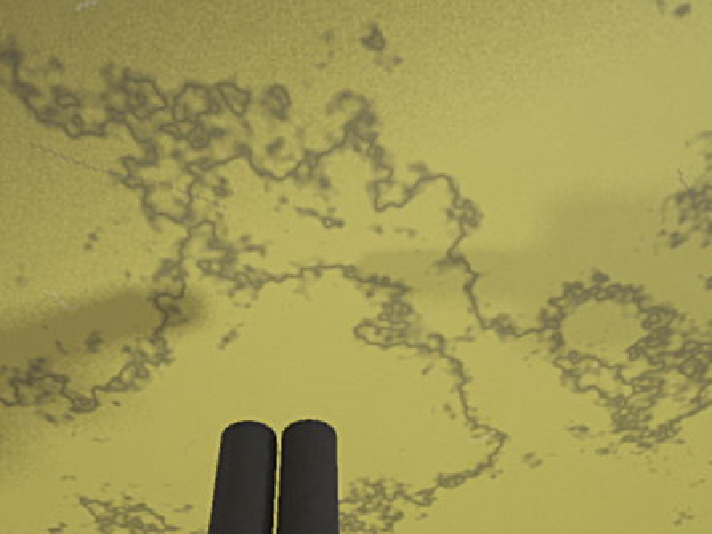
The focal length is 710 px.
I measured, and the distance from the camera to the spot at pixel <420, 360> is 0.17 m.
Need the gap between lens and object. 0.17 m
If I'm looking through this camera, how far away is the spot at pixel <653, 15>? approx. 0.127 m
